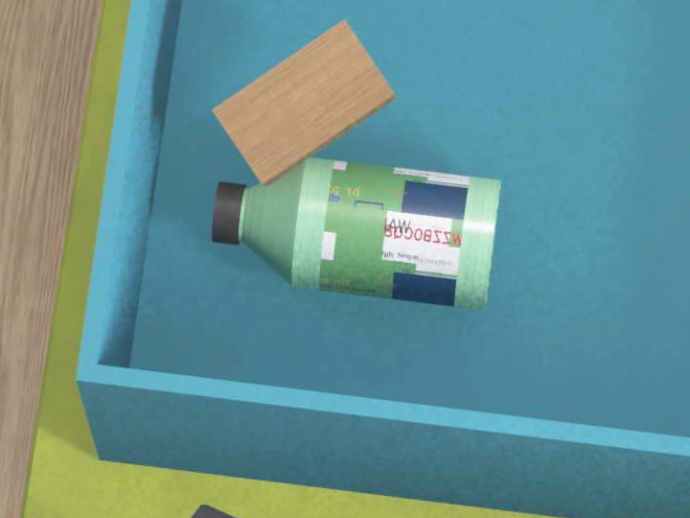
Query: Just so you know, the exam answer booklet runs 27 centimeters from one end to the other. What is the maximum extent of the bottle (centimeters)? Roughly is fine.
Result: ~14 centimeters
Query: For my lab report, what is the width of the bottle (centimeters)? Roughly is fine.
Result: ~6 centimeters
